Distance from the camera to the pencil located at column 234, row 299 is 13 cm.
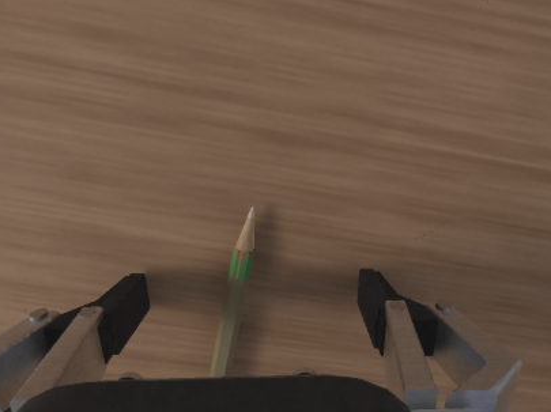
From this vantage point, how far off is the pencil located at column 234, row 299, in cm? 13 centimeters.
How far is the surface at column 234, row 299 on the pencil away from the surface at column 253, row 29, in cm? Roughly 10.9 centimeters.
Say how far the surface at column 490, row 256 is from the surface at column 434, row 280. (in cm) Roughly 2.7 centimeters.
